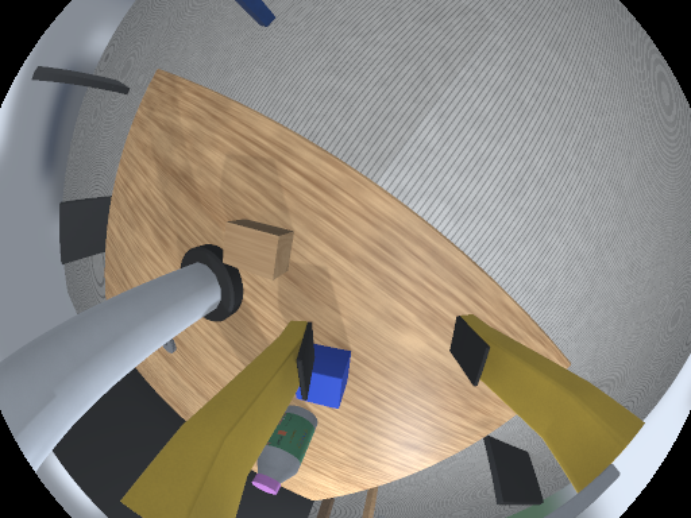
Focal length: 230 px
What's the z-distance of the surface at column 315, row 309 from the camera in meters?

The depth is 0.225 m.

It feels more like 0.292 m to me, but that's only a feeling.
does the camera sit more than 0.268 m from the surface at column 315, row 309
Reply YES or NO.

NO

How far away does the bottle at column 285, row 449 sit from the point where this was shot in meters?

The bottle at column 285, row 449 sits about 0.199 m away.

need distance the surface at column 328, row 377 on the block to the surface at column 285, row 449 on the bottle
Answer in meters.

0.126 m

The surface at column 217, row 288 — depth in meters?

It's 0.218 m away.

